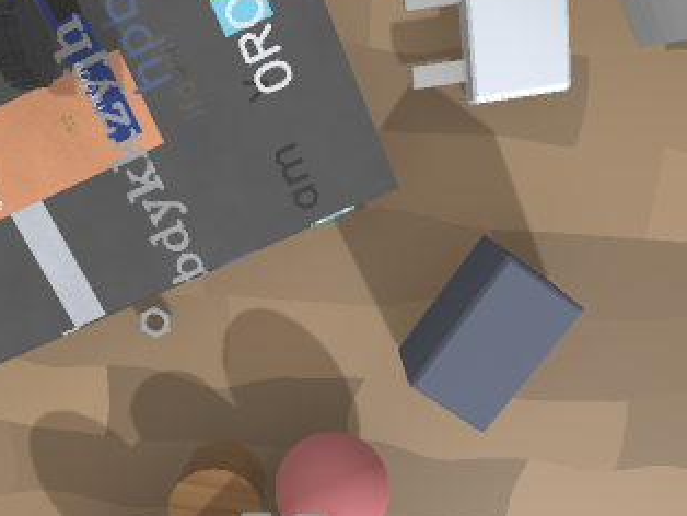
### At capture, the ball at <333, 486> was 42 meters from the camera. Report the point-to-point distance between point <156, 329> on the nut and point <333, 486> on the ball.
Approximately 0.082 meters.

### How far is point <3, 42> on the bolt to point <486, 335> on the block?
approx 0.153 meters

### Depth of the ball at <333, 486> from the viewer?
That 42 meters doesn't fit this picture. I'd estimate 0.227 meters.

